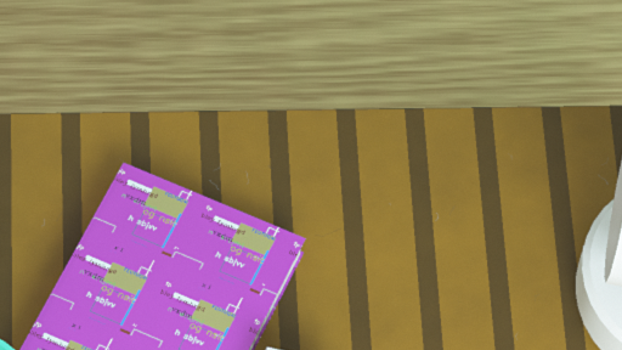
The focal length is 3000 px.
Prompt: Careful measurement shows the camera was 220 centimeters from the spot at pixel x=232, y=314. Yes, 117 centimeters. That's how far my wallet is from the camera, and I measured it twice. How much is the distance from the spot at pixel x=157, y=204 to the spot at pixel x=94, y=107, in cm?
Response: It comes to 111 centimeters.

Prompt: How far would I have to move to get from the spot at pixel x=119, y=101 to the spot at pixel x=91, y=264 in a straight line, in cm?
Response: Straight line: 114 centimeters.

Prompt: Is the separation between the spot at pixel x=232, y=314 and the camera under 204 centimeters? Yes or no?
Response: no

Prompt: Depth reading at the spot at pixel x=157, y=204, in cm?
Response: That's 224 centimeters.

